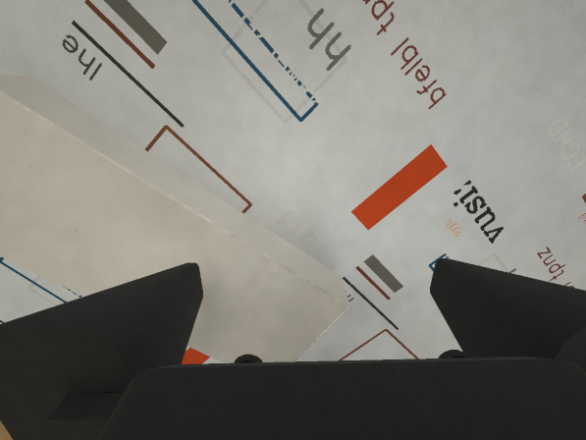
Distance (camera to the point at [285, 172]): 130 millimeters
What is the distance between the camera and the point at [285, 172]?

130 millimeters

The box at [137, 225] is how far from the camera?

roughly 110 millimeters

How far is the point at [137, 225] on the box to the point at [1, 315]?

roughly 127 millimeters

